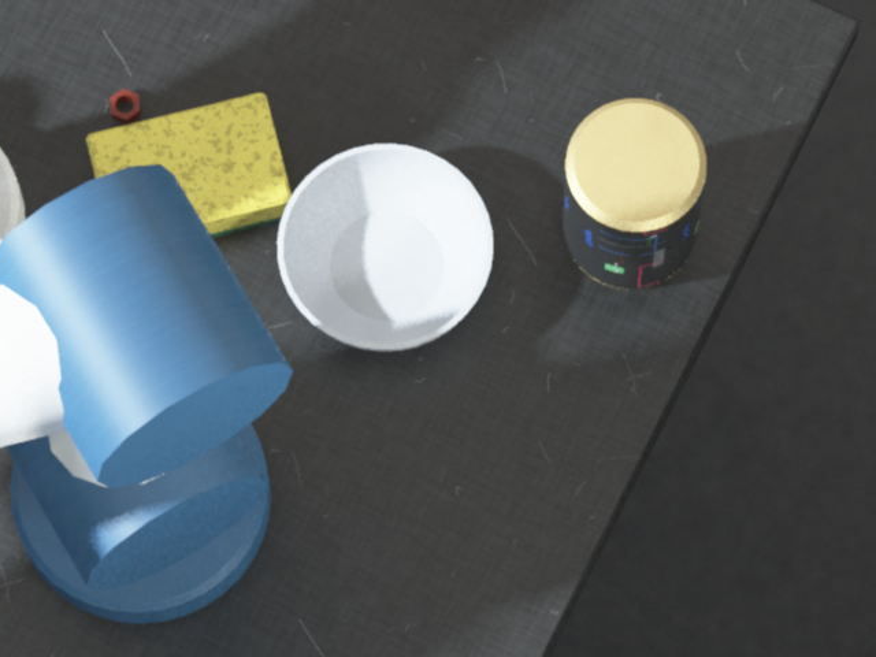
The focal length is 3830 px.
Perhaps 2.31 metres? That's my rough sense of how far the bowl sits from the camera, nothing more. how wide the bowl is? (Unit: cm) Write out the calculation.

Depth ~ 208.0 cm
Endpoints: (310, 321), (459, 172)
Span in the image = sqrt((459 - 310)**2 + (321 - 172)**2) = 211 px
Actual span = depth * span in the image / focal length = 208.0 * 211 / 3830 = 11.5 cm
